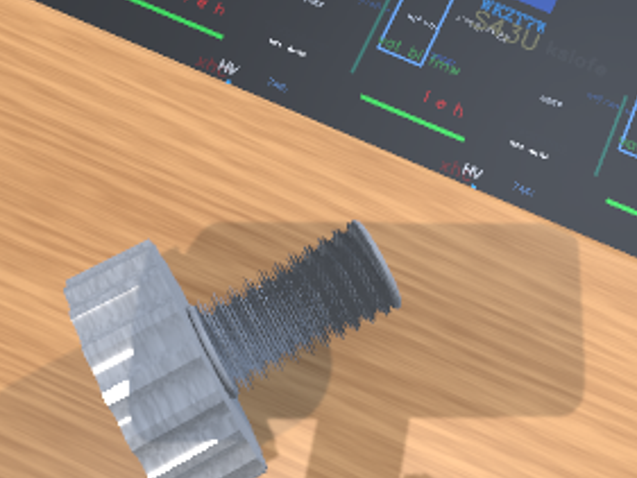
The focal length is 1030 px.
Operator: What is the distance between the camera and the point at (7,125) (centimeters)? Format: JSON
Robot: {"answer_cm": 23.6}
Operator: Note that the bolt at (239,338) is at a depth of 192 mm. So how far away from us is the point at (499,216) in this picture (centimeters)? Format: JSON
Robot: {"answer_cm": 22.7}
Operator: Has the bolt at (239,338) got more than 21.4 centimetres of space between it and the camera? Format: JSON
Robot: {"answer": false}
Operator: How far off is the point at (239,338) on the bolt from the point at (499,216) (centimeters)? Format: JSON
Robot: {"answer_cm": 6.9}
